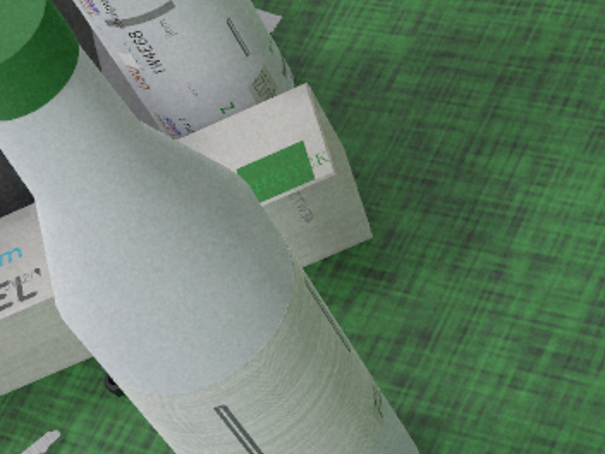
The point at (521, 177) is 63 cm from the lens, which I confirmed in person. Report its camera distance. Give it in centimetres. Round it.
63 cm
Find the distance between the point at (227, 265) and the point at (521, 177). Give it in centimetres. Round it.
20 cm
